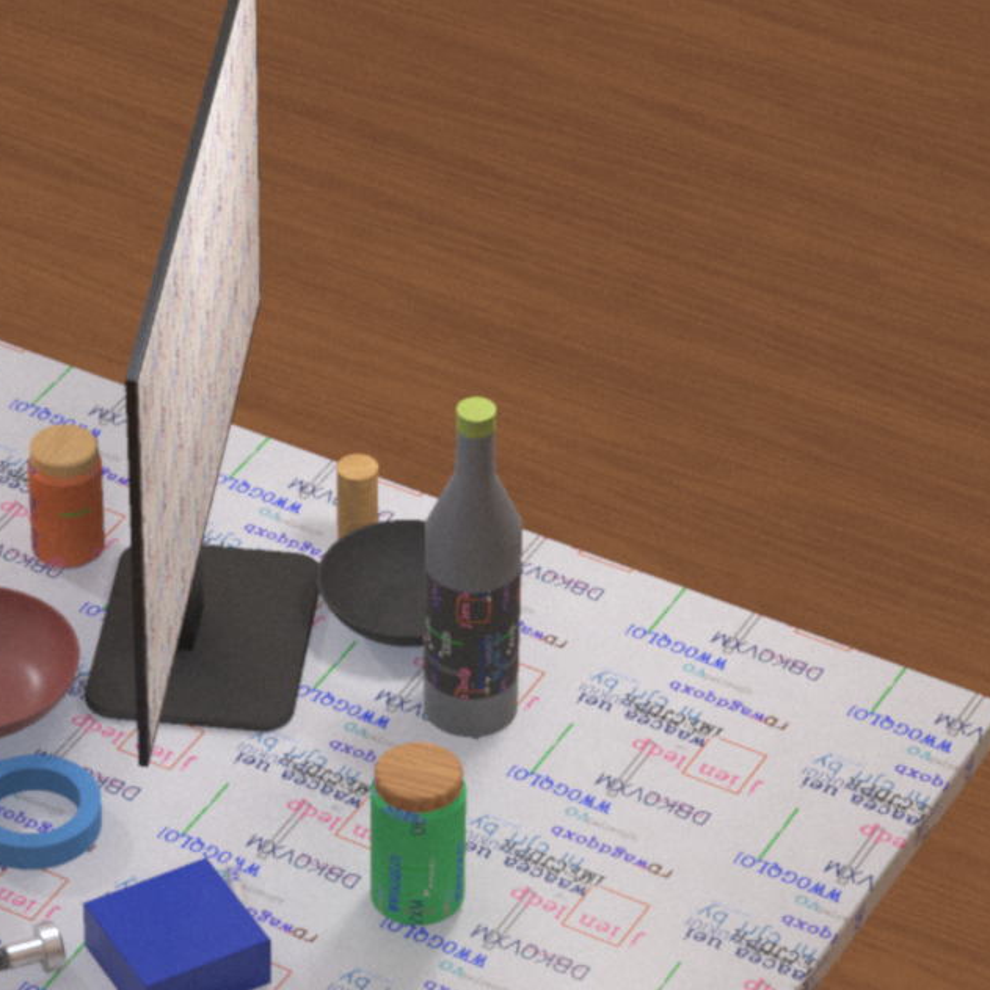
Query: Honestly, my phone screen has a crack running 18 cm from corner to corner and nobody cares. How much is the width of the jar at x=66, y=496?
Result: About 6 cm
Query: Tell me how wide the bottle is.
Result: About 7 cm
